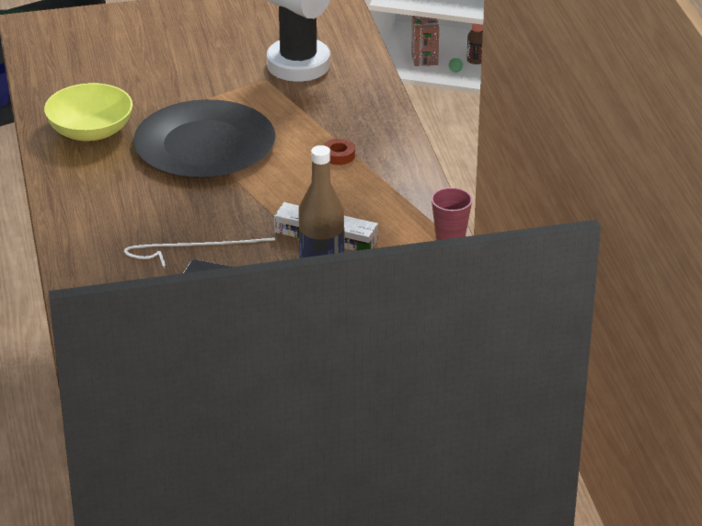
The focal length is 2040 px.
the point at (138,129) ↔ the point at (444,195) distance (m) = 0.65
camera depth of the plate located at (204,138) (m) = 3.89
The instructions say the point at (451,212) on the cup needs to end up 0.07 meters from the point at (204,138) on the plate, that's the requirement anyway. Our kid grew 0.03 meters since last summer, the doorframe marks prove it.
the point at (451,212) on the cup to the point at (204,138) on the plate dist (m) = 0.59
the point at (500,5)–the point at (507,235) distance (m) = 1.59
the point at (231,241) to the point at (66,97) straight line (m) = 0.55
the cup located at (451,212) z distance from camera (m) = 3.55
